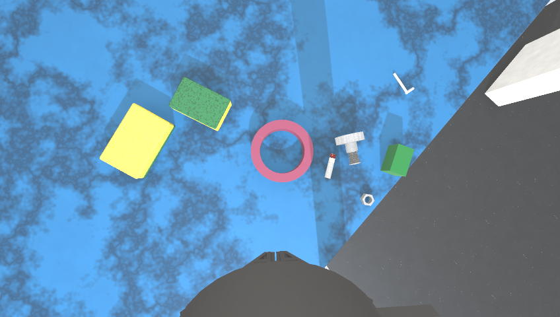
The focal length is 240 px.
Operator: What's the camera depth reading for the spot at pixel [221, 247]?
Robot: 42.6 cm.
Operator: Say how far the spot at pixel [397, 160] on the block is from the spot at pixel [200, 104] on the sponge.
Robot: 34.3 cm.
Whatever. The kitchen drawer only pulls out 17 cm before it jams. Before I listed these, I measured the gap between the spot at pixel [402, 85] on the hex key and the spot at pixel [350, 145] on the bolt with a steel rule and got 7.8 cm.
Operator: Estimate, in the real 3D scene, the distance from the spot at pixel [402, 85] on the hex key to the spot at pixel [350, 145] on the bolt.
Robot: 7.8 cm.
